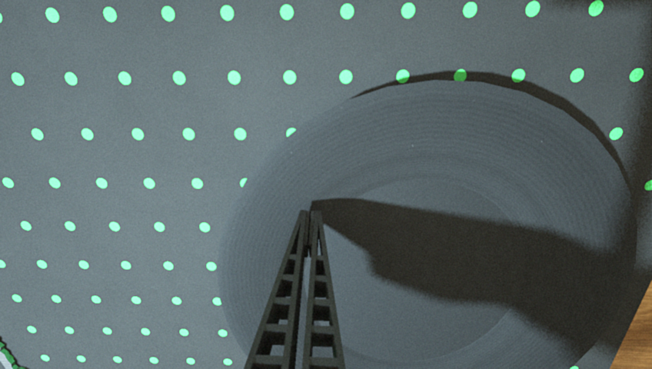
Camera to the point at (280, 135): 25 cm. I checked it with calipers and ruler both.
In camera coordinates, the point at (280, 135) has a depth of 25 cm.
